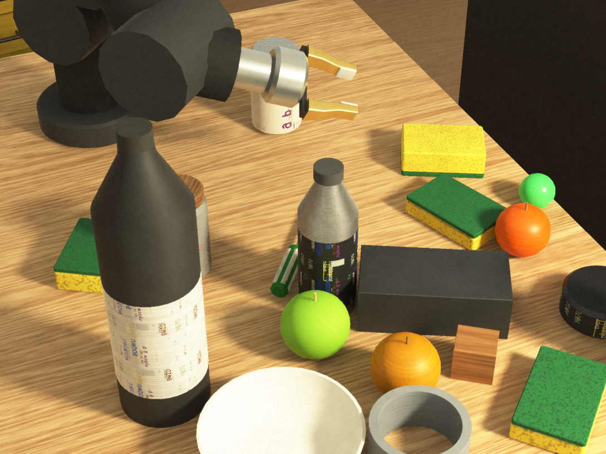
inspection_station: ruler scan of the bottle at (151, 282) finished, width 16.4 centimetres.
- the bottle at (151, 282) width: 16.4 centimetres.
